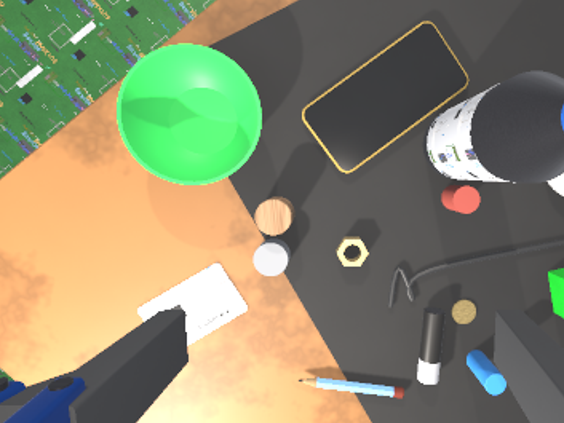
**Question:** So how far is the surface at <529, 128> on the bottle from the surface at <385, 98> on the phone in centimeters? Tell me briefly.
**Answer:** ~17.3 centimetres

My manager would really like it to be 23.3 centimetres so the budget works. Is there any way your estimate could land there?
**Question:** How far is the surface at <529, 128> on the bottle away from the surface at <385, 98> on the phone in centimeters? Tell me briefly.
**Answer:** approx 17.3 centimetres

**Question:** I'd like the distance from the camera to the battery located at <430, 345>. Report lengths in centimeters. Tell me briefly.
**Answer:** Around 34.4 centimetres.

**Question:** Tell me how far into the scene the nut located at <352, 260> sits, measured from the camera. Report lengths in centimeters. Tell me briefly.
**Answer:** Somewhere near 35.5 centimetres.

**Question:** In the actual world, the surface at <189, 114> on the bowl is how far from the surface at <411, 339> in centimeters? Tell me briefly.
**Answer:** Around 29.8 centimetres, point to point.

